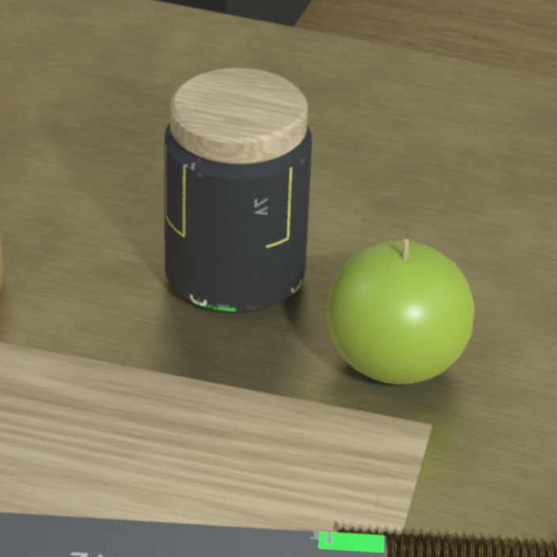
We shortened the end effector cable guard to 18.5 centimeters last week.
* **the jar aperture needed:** 6.8 centimeters
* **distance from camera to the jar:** 92.7 centimeters
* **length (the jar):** 11.8 centimeters
